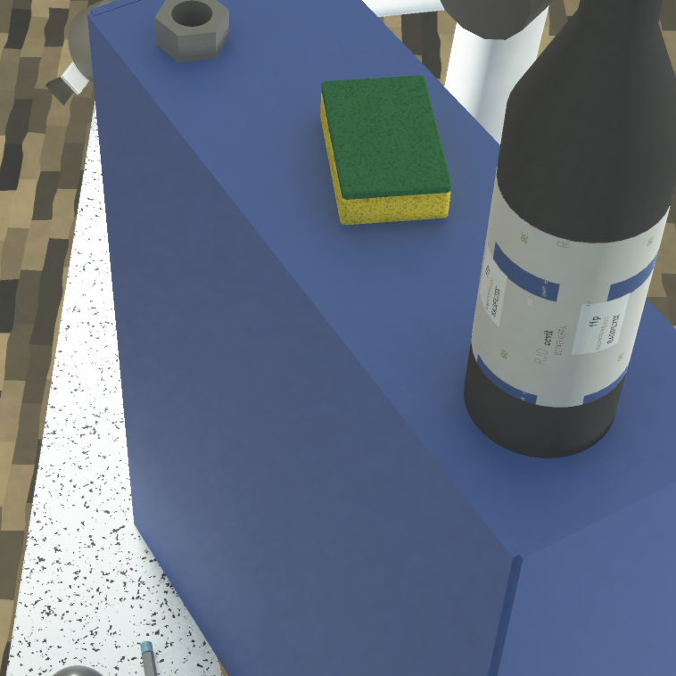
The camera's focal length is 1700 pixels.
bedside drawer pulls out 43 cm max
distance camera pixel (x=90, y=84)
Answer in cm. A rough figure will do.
The depth is 320 cm.
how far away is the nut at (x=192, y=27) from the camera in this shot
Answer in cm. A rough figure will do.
I'd estimate 100 cm.
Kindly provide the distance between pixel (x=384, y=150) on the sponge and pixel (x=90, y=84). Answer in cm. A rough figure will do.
About 235 cm, straight-line.
